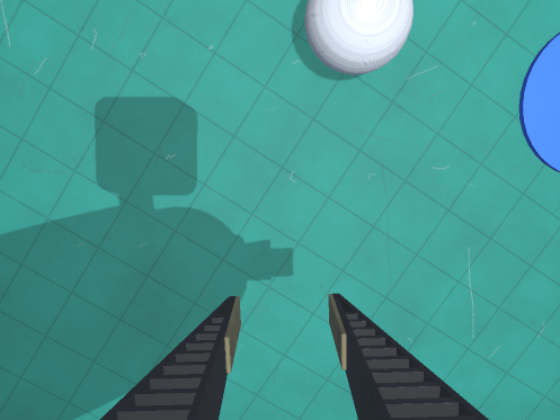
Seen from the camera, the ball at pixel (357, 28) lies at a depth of 0.19 m.
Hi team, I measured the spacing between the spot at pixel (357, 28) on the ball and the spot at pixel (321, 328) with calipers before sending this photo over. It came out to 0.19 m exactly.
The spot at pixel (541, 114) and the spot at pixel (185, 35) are 0.23 m apart.
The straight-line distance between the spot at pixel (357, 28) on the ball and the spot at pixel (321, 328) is 0.19 m.
